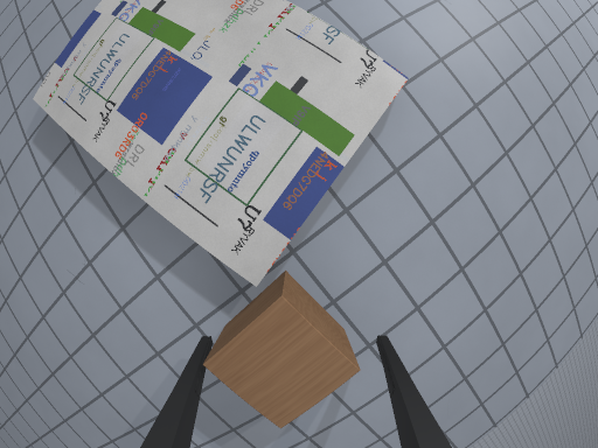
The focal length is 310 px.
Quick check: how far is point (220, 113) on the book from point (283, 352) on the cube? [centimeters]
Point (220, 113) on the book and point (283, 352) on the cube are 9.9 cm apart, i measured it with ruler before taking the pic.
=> I get 9.9 cm.
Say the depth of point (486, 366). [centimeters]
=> It's 14.8 cm away.
